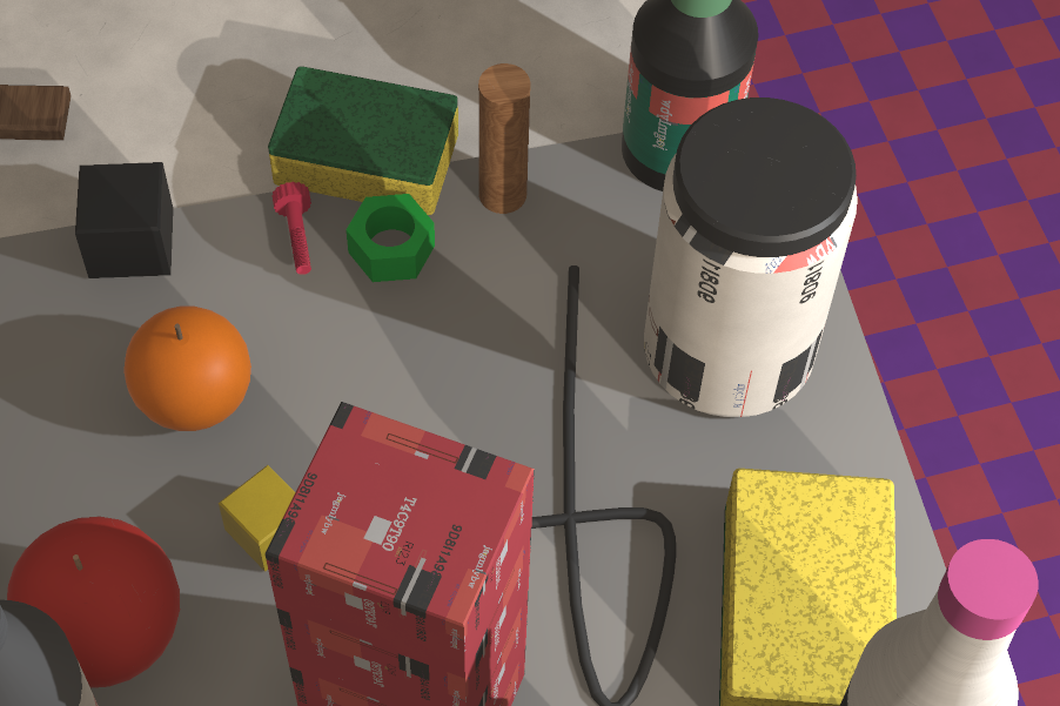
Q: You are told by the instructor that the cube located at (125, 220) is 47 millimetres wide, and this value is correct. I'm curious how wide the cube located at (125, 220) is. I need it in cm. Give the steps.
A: Physical span: about 4.7 cm (given)
There's nothing to calculate: the width is 4.7 cm.
